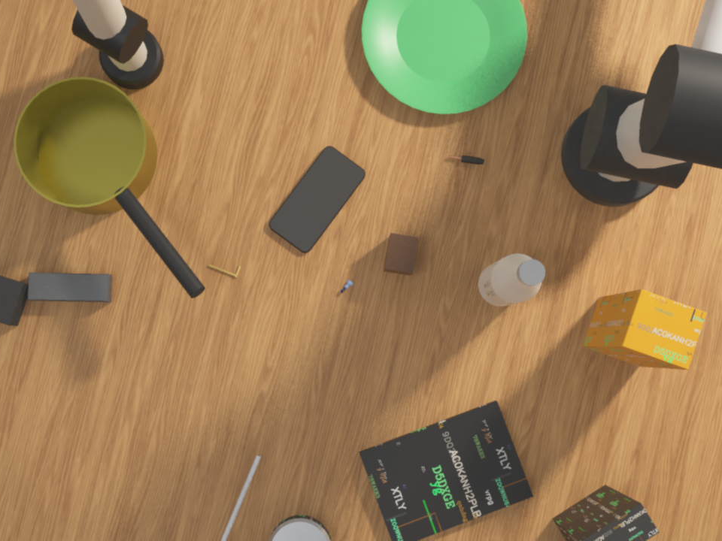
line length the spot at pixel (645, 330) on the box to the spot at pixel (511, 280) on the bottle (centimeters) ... 16.6
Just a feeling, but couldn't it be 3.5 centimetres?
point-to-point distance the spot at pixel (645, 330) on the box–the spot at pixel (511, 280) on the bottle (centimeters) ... 16.6
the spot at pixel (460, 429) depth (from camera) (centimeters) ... 137.1
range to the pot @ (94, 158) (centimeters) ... 139.7
